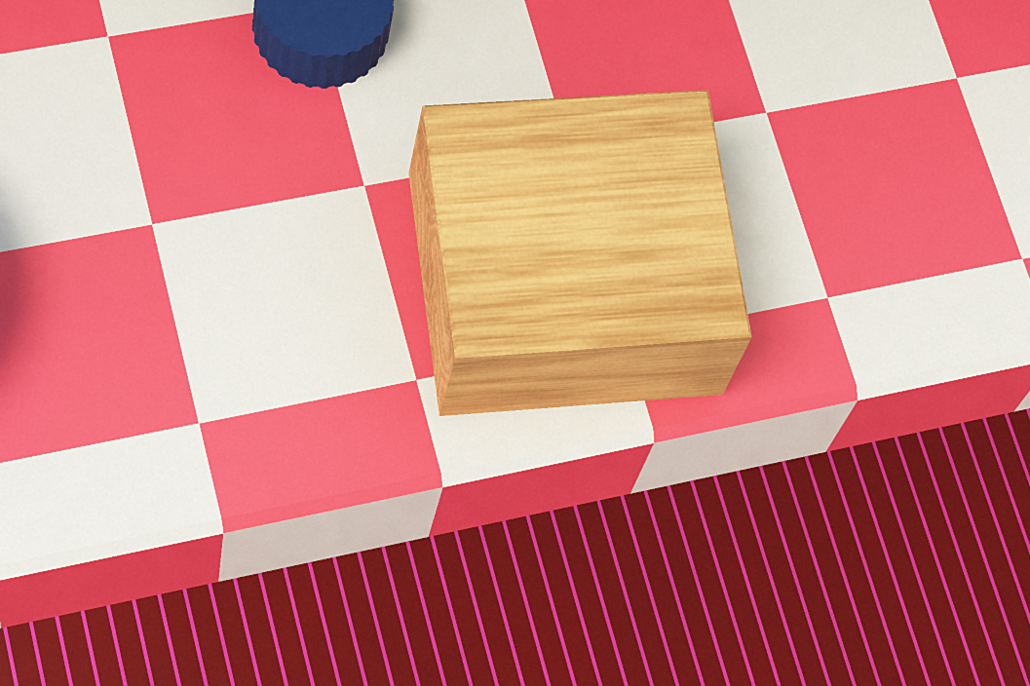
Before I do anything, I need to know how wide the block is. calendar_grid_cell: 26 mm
Approximately 56 mm
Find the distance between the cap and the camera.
Approximately 515 mm
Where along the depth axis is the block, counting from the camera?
Approximately 485 mm
